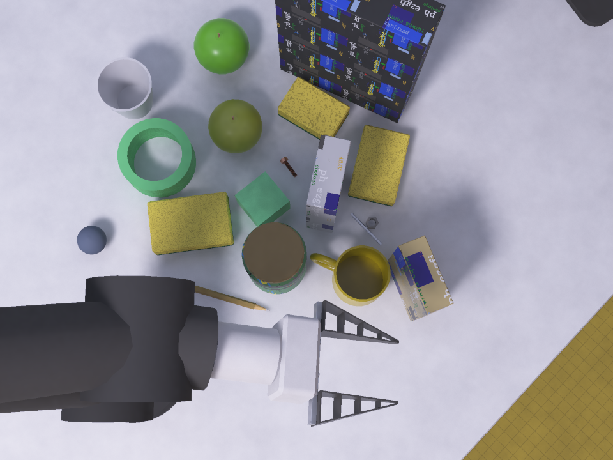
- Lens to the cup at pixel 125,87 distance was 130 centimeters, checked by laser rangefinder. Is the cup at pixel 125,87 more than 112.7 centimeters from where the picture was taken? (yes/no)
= Yes
